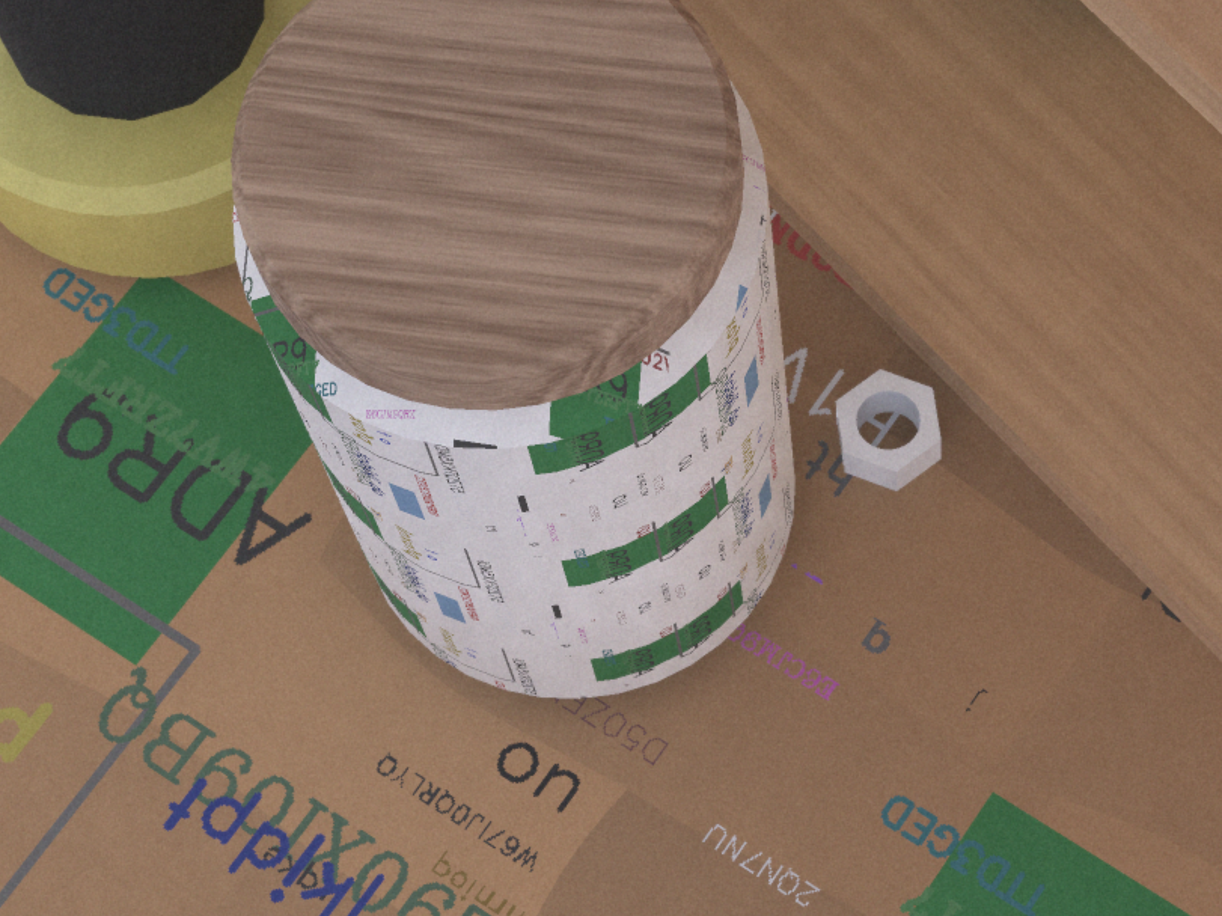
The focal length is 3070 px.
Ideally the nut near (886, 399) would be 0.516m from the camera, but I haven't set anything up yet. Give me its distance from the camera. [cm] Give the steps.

Real size ≈ 1.9 cm
Opposite edges: (839, 437), (937, 422)
Size in pixels = √((937 − 839)² + (437 − 422)²) = 99 px
Distance from the camera = focal length × real size ÷ size in pixels = 3070 × 1.9 ÷ 99 = 58.9 cm
